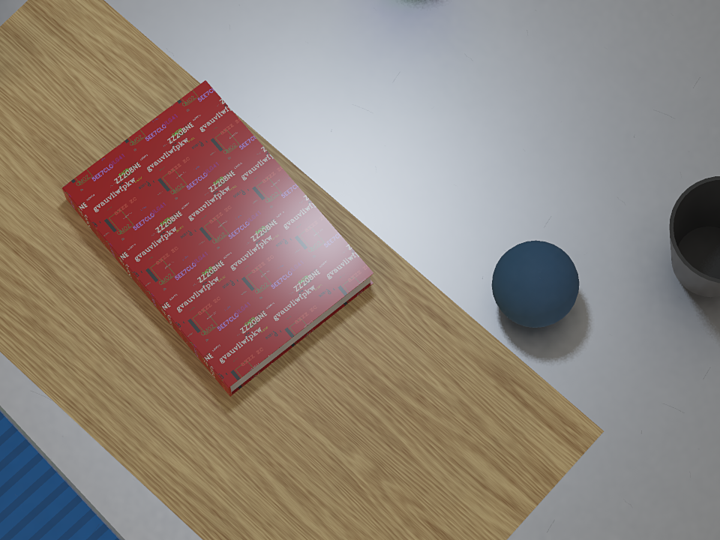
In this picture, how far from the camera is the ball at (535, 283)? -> 4.9 ft
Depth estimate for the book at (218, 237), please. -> 5.1 ft
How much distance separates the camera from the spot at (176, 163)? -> 5.1 ft
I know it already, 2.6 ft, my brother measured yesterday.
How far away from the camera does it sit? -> 2.6 ft
